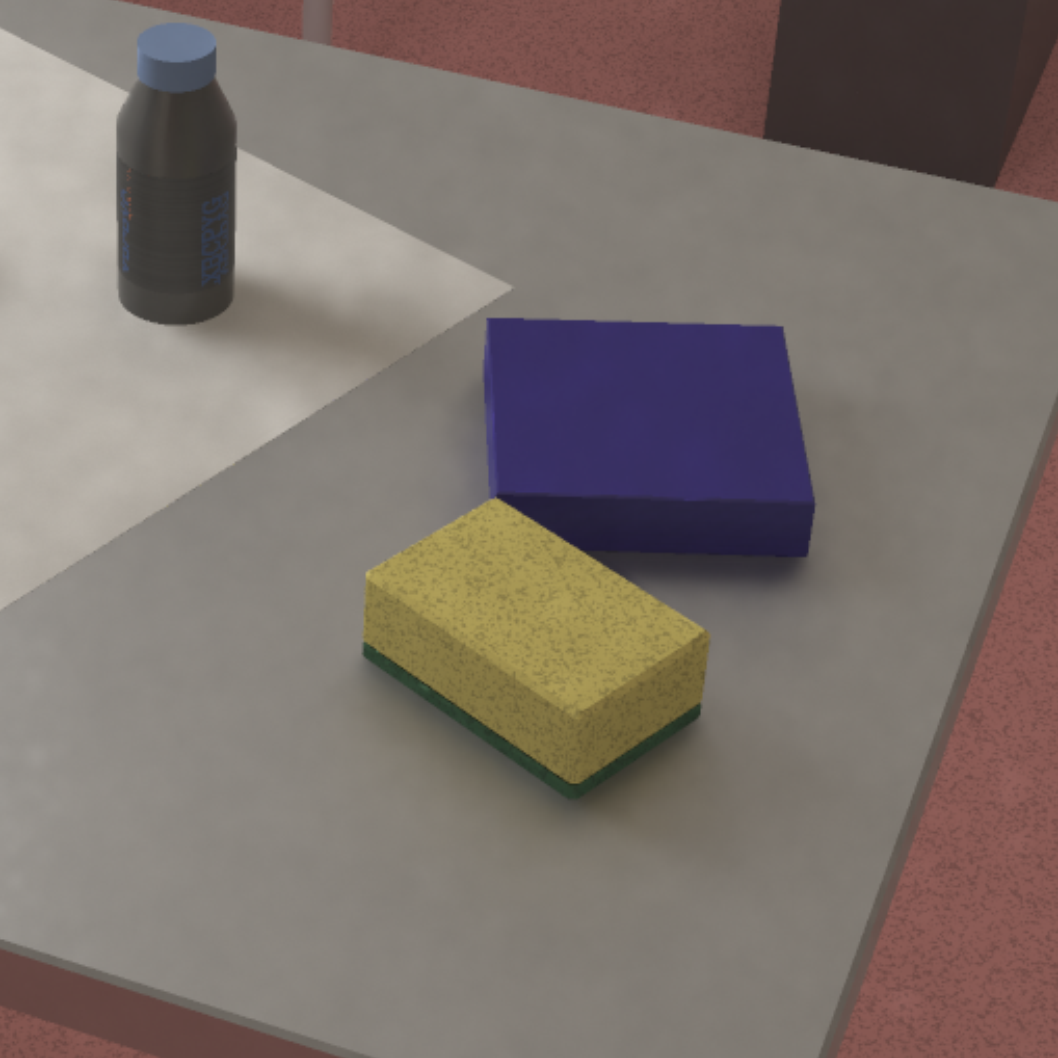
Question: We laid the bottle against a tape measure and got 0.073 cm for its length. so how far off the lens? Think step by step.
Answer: 0.073 cm can't be right, so I'll go by the picture.
True span ≈ 12.0 cm
Edge pixels: (176, 23), (176, 325)
Span in the image = 325 - 23 = 302 px
Focal length ≈ 3200 px
Distance = focal length · true span / span in the image = 3200 · 12.0 / 302 = 127.2 cm
